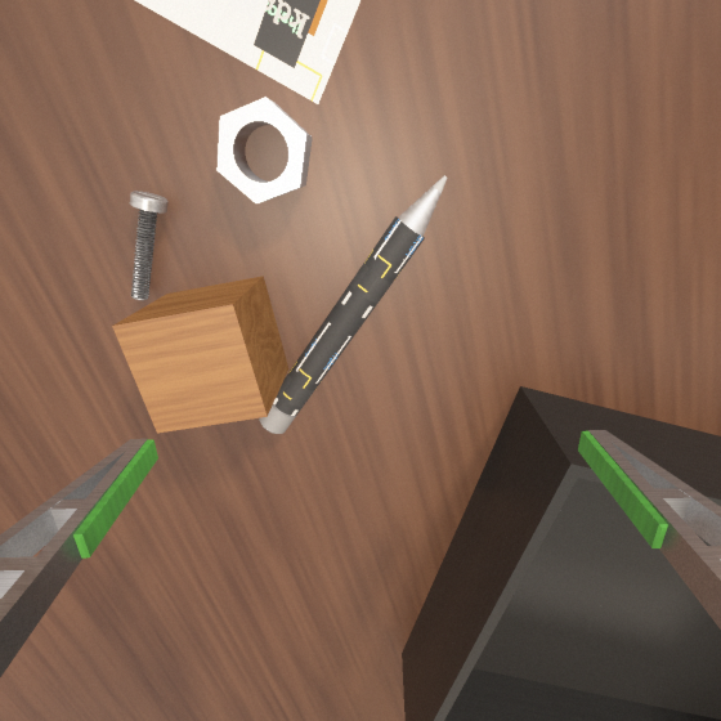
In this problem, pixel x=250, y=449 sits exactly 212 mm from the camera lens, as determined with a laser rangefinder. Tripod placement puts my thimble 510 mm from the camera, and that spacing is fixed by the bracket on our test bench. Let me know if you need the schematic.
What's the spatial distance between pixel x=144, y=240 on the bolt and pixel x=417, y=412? 130 mm
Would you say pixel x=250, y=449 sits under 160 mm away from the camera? no
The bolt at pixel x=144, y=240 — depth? 167 mm
